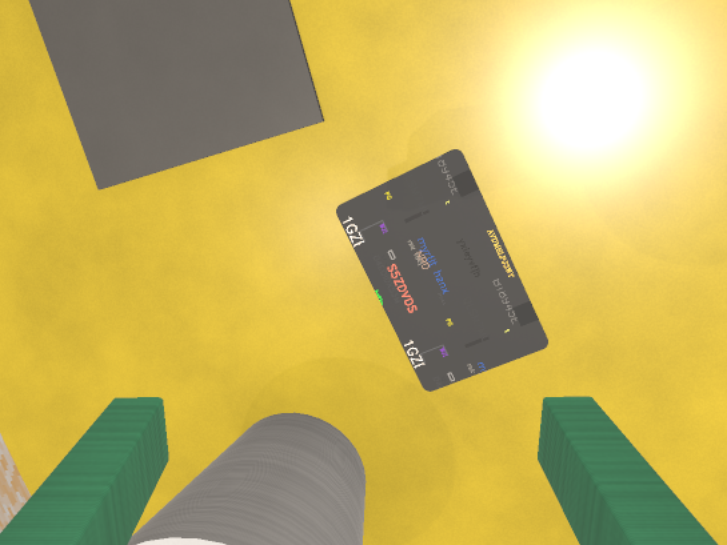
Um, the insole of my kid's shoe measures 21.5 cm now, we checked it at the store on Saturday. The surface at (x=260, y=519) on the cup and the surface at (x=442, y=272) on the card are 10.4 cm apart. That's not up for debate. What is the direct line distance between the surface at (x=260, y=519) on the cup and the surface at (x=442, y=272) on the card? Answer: 10.4 cm
